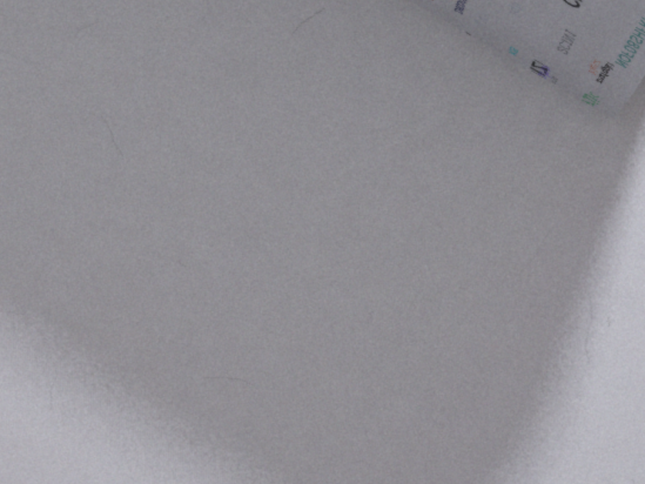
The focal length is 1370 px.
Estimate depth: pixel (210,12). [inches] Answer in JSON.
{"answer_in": 20.1}
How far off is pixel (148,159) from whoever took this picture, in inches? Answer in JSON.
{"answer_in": 19.5}
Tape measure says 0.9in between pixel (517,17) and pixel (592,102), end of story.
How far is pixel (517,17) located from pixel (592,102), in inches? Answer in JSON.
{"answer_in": 0.9}
